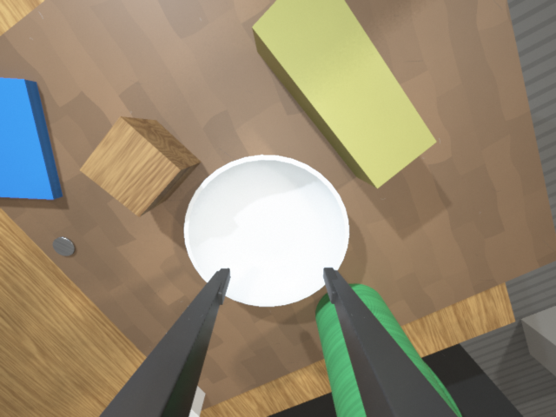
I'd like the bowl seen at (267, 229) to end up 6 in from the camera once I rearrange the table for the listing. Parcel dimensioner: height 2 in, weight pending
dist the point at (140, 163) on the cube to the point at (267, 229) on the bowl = 4 in.
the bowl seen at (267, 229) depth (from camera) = 8 in.
